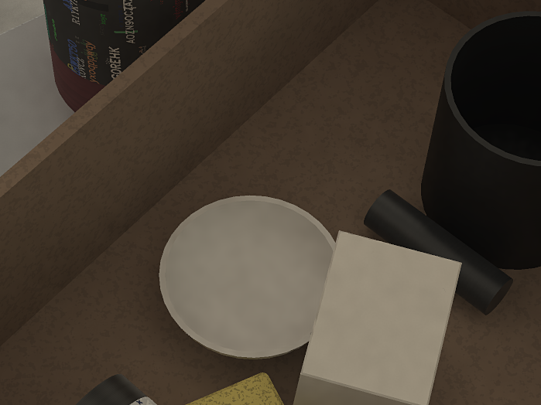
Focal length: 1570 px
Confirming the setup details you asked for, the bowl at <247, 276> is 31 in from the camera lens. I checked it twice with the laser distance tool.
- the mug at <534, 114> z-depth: 32.6 in
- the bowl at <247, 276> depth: 31 in
